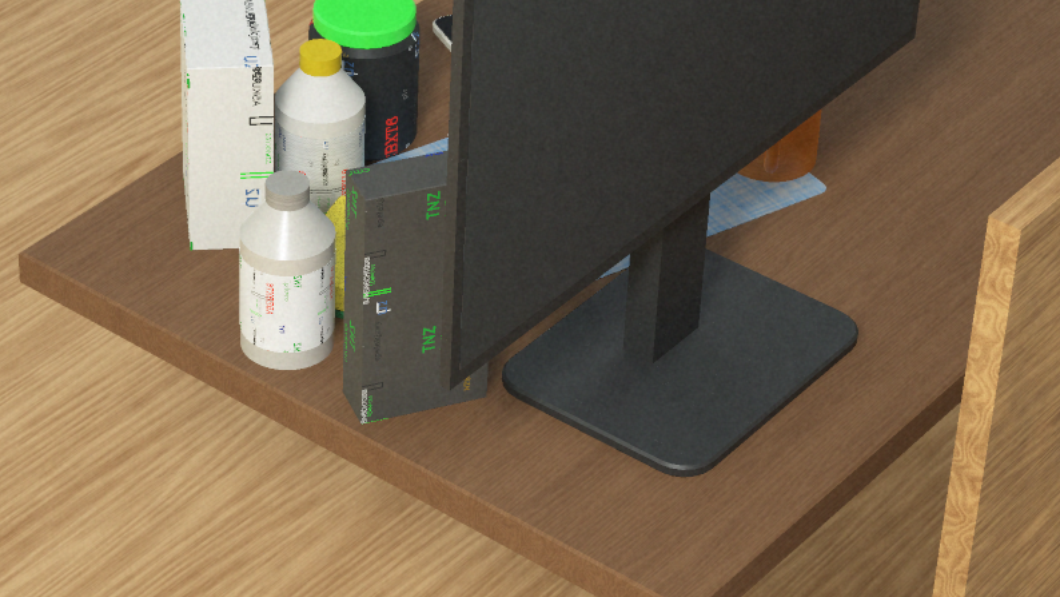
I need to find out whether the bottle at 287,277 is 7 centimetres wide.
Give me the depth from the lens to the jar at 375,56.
247 centimetres
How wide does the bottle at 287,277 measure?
6 centimetres
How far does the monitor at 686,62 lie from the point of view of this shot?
217 centimetres
